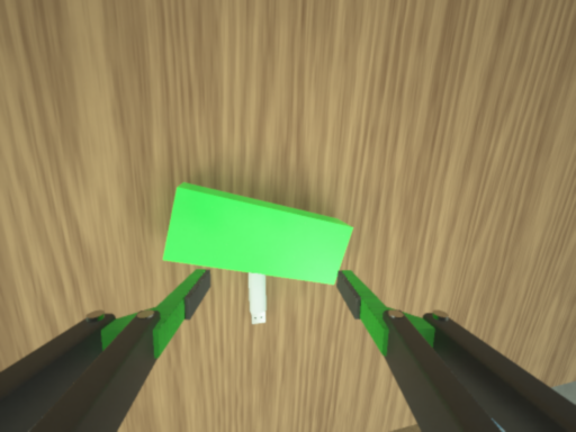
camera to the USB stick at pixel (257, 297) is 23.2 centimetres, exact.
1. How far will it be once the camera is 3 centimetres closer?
20.2 centimetres
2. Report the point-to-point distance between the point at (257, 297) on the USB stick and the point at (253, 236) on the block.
7 centimetres
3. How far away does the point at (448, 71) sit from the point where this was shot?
23.7 centimetres
